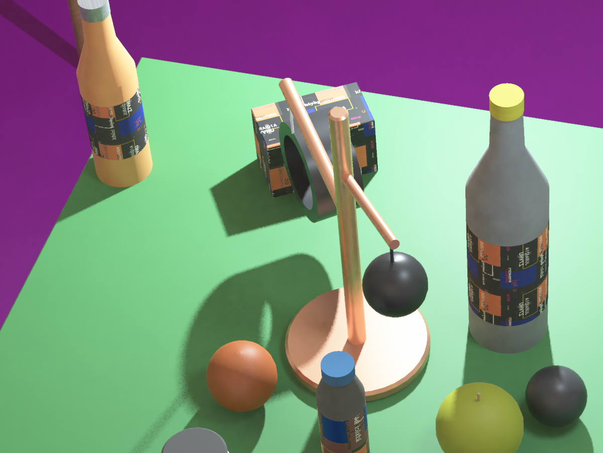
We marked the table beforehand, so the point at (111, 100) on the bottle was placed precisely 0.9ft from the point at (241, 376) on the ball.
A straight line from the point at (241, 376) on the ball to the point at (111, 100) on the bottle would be 0.9ft long.
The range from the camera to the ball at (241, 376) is 5.2ft.
